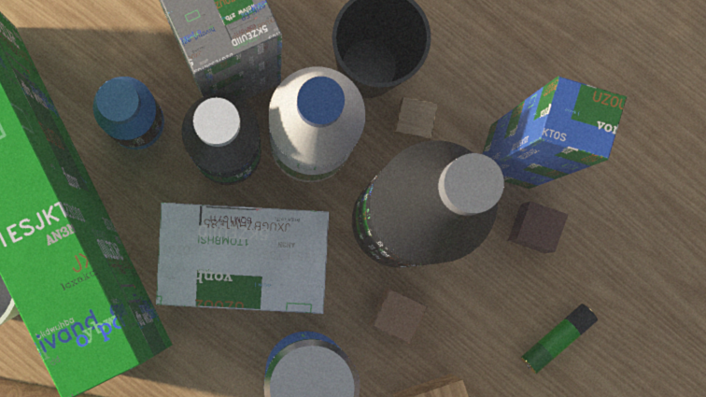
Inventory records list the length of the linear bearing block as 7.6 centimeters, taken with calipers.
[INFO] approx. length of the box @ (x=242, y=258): 12.2 centimeters.
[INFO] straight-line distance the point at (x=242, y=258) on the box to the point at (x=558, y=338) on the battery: 26.1 centimeters.
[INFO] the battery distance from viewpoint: 77.8 centimeters.
